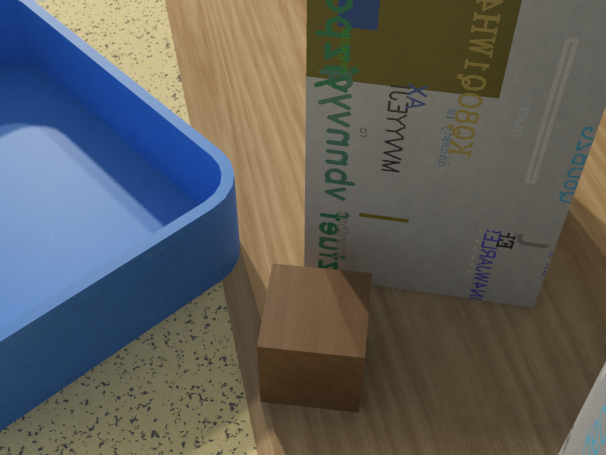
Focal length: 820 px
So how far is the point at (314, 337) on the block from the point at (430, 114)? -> roughly 6.6cm
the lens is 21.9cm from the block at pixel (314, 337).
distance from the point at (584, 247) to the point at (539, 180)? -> Straight line: 6.9cm.
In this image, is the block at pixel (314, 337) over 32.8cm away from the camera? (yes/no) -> No.
